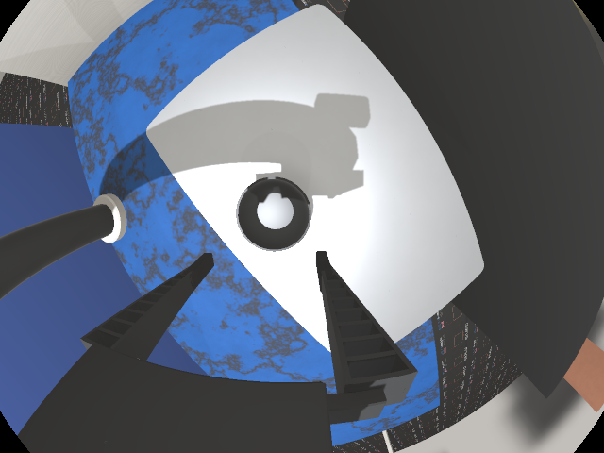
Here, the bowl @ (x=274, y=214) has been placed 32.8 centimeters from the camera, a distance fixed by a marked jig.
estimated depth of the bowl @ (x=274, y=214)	32.8 centimeters.
